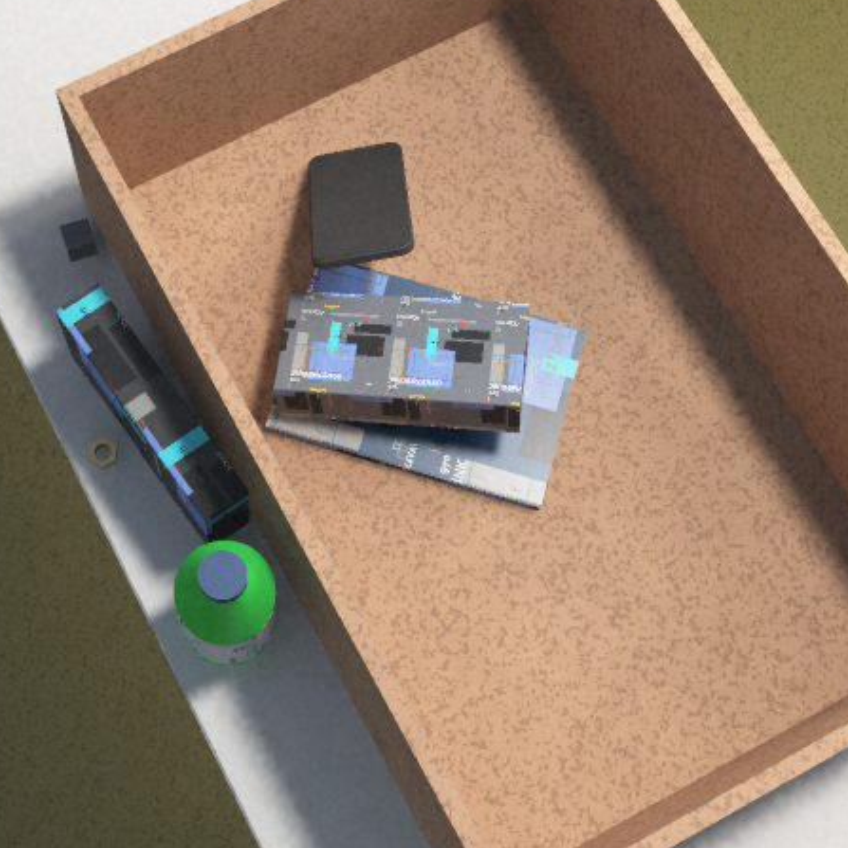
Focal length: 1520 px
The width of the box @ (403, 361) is 92 millimeters.
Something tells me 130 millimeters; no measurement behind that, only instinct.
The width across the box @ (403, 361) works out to 92 millimeters.
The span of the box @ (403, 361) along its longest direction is 170 millimeters.
